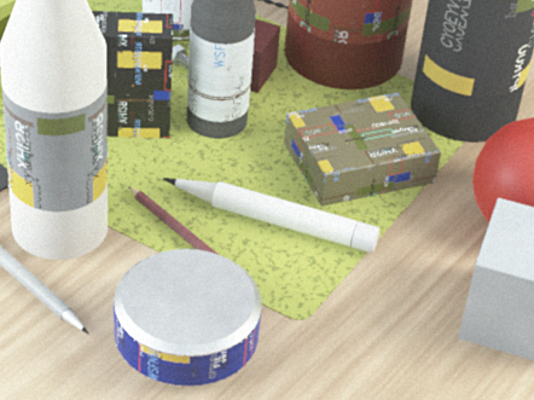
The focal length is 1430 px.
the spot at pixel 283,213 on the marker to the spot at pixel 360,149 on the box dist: 2.9 in
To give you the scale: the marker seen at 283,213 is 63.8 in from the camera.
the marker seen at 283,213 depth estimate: 63.8 in
